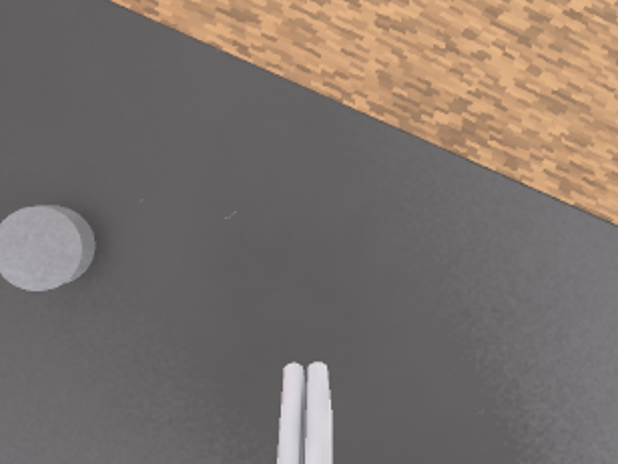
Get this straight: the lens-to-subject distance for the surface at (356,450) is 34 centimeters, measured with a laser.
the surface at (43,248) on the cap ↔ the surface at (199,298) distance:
9 centimeters
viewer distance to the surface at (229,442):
34 centimeters
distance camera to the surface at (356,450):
34 centimeters
